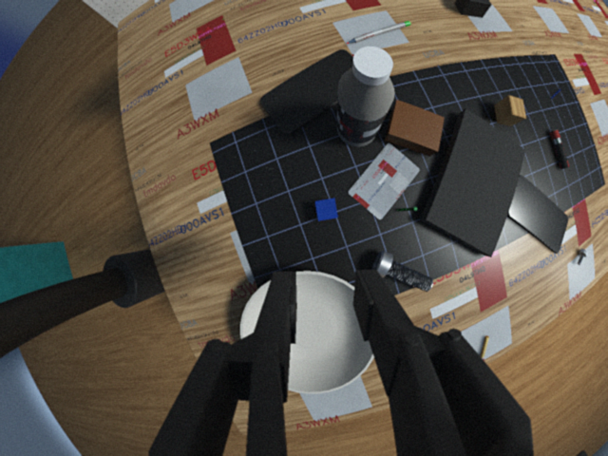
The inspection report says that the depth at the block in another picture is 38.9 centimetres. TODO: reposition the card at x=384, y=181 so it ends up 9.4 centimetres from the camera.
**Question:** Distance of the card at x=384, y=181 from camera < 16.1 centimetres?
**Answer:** no

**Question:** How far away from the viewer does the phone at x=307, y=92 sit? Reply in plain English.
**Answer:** The z-distance from the camera to the phone at x=307, y=92 is 31.2 centimetres.

